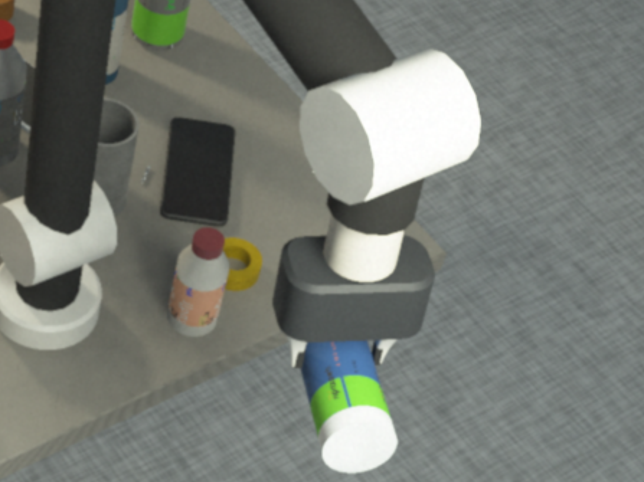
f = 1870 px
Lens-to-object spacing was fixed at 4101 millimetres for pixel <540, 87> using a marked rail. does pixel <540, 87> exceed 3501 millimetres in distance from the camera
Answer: Yep.
